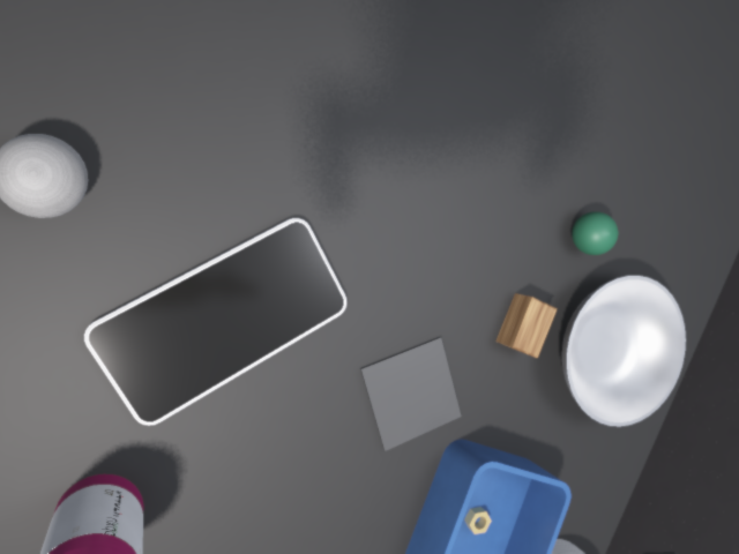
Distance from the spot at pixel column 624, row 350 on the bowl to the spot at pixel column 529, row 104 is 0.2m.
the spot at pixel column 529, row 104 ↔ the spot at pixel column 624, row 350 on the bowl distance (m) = 0.2
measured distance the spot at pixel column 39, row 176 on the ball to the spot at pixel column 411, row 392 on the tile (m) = 0.243
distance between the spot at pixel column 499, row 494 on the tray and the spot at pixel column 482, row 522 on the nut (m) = 0.023
